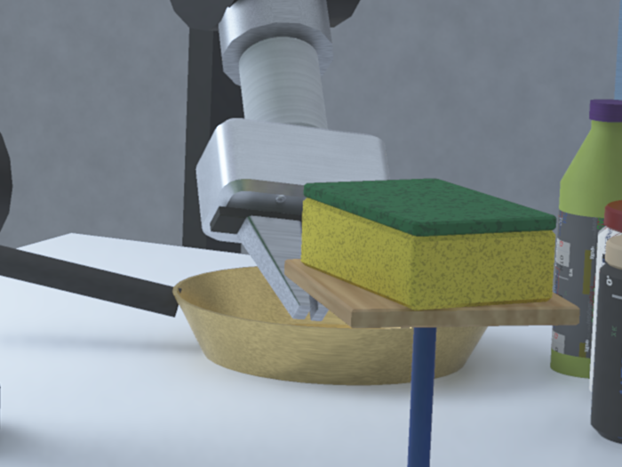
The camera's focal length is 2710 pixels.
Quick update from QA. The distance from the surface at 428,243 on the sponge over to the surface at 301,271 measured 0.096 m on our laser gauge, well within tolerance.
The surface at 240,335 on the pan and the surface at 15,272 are 0.192 m apart.
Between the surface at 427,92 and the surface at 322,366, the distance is 2.789 m.
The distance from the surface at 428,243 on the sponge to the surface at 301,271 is 0.096 m.
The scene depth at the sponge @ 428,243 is 1.092 m.
